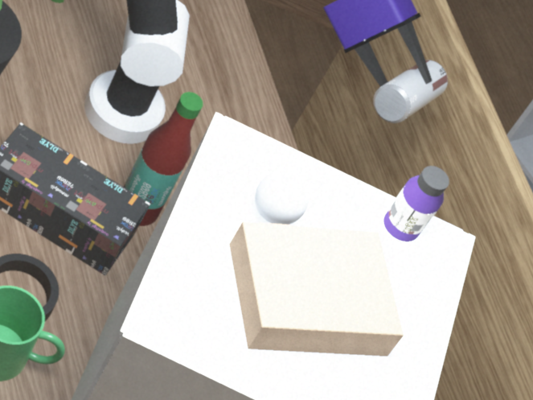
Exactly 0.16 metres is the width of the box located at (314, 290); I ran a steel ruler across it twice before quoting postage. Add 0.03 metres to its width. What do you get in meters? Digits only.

0.19

